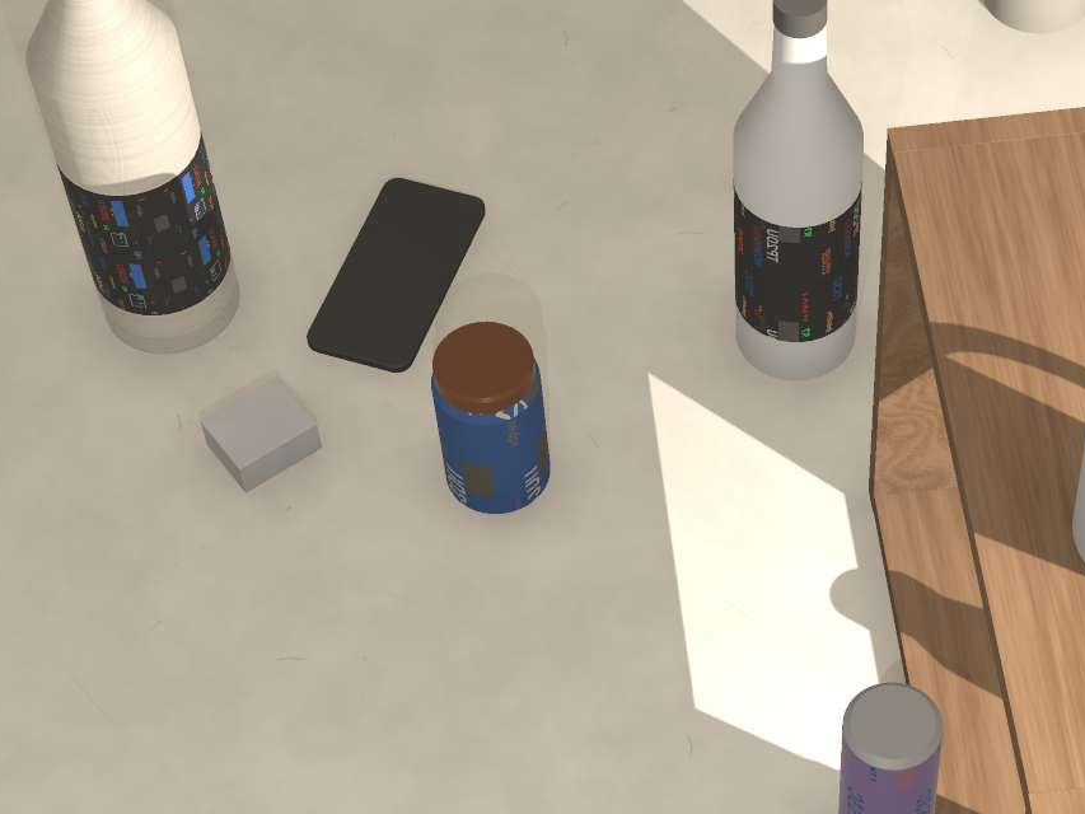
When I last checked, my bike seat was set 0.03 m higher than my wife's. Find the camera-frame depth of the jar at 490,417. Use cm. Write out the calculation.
Real size ≈ 6.3 cm
Edges: (438, 425), (543, 410)
Size in the image = sqrt((543 - 438)^2 + (425 - 410)^2) = 106 px
Focal length ≈ 2860 px
Distance from the camera = focal length * real size / size in the image = 2860 * 6.3 / 106 = 170.0 cm
